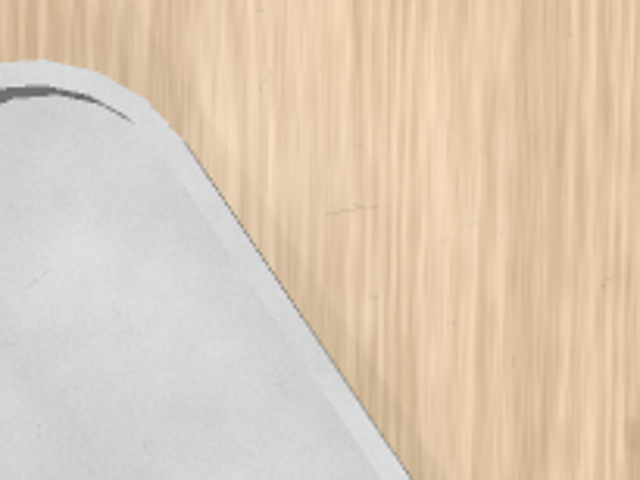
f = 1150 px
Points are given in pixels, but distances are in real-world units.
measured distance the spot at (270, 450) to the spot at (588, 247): 8.3 centimeters.
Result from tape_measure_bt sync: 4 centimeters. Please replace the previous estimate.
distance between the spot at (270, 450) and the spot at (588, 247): 4 centimeters.
